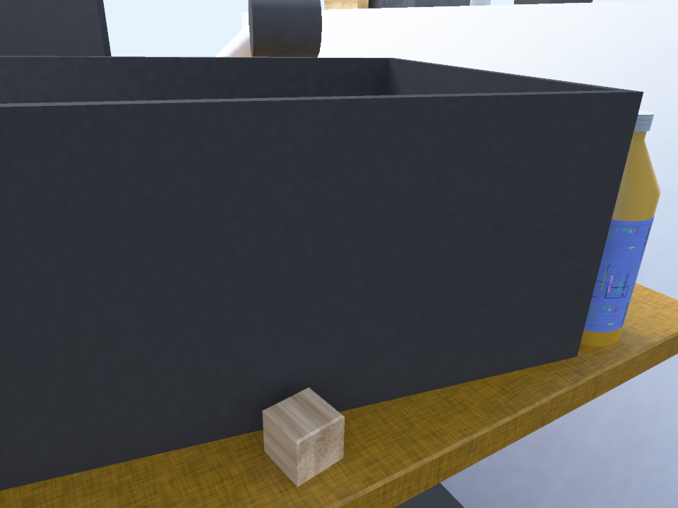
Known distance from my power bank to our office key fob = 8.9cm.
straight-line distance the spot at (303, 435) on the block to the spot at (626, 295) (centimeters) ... 31.3
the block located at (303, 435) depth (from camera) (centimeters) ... 30.1
